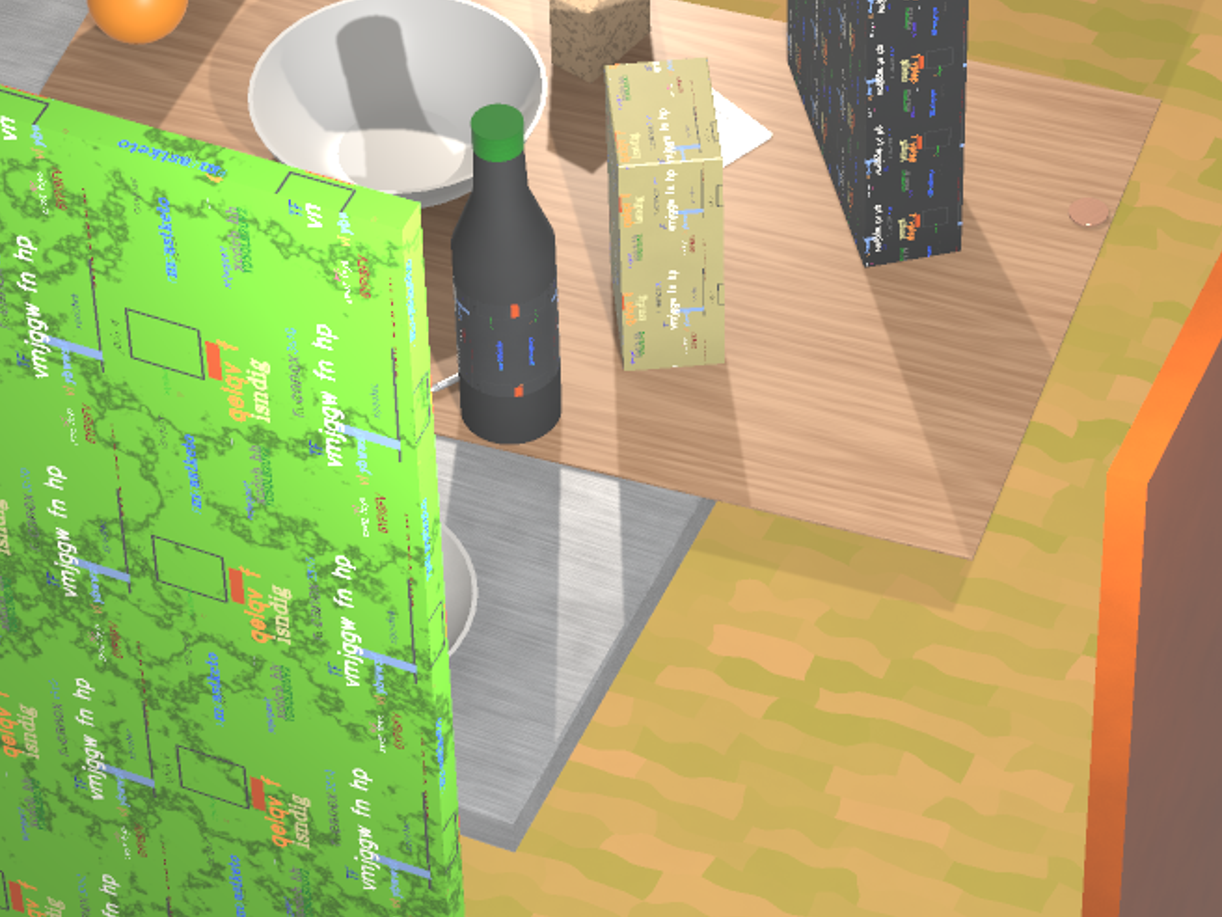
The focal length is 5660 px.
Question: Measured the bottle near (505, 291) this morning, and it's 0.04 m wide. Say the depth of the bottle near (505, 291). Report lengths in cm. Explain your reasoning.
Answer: Physical span ≈ 4.0 cm (as stated)
Endpoints: (452, 277), (555, 272)
Span in pixels = √((555 - 452)² + (277 - 272)²) = 103 px
Distance = focal length × physical span / span in pixels = 5660 × 4.0 / 103 = 219.8 cm
